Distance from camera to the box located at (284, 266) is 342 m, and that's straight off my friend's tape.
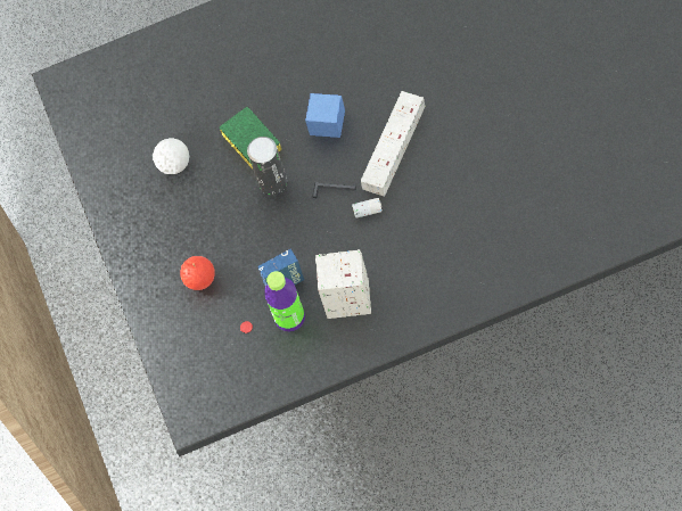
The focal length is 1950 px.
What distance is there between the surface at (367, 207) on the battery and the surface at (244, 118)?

30 centimeters.

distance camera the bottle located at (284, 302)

335 centimeters.

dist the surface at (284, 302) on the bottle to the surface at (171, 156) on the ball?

40 centimeters.

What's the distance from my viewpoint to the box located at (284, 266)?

That 342 m doesn't fit this picture. I'd estimate 342 centimeters.

